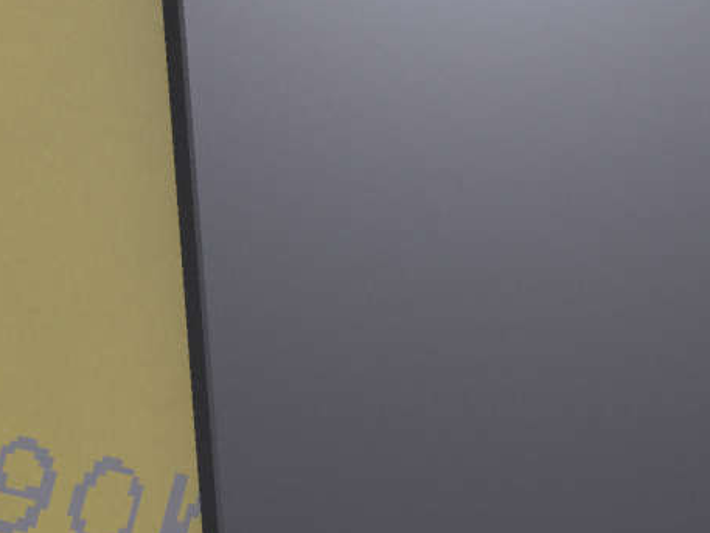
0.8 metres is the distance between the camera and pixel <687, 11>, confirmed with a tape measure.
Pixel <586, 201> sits 0.795 metres from the camera.
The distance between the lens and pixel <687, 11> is 0.8 metres.
